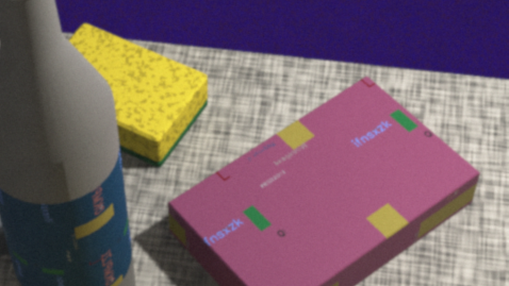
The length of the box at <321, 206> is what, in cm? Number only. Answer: 18.1
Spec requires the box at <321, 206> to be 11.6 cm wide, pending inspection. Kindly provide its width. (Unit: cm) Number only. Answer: 11.5
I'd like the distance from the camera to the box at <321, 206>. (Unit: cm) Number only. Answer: 78.2
